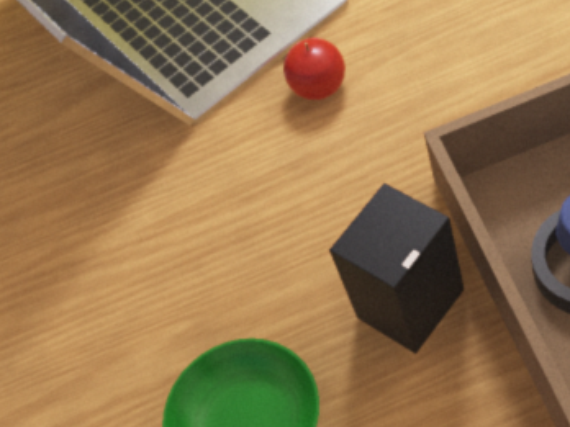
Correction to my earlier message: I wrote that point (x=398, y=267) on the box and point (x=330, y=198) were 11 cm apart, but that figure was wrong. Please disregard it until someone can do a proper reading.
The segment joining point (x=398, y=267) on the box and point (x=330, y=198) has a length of 21 cm.
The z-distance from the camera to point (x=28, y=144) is 110 cm.
